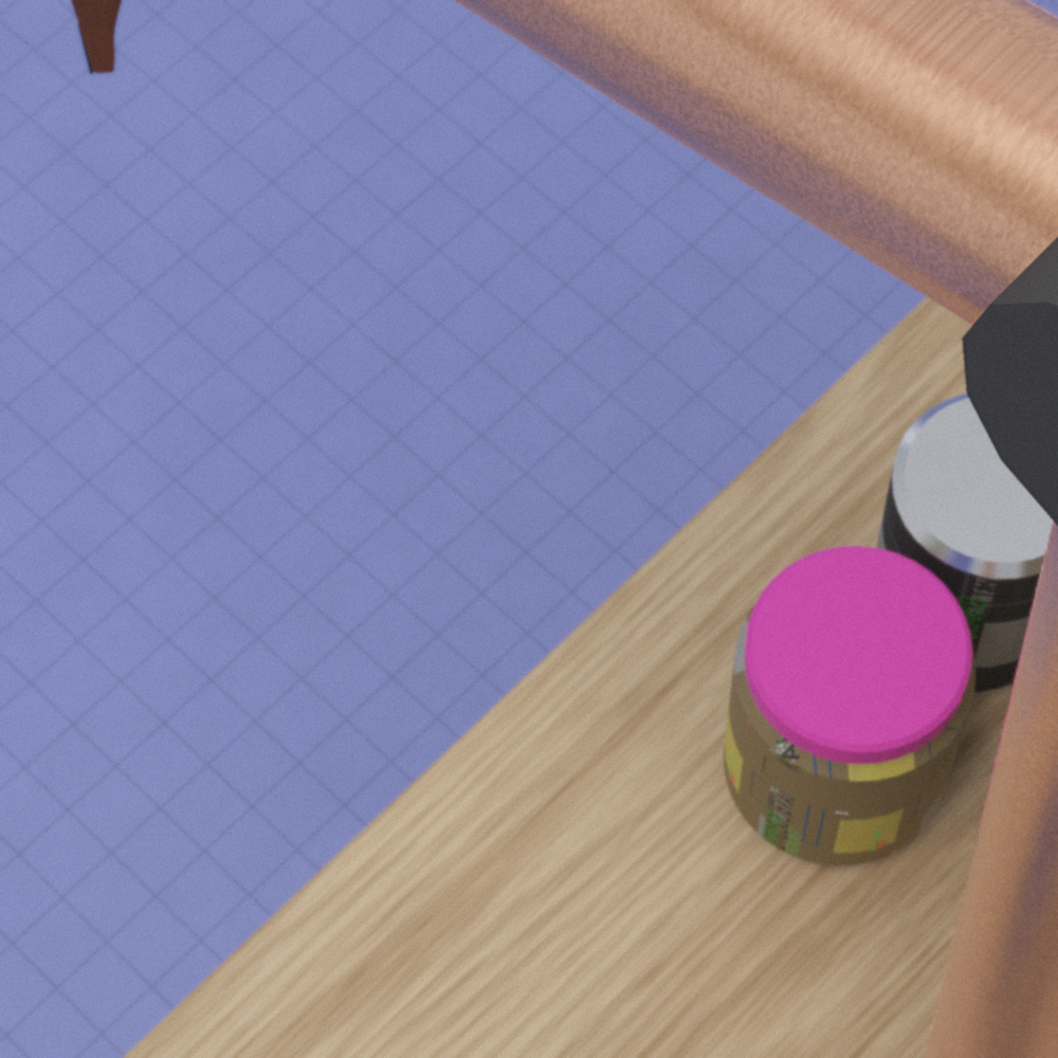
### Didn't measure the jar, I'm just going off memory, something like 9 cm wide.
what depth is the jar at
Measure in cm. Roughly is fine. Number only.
99

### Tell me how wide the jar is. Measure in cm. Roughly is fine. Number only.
8

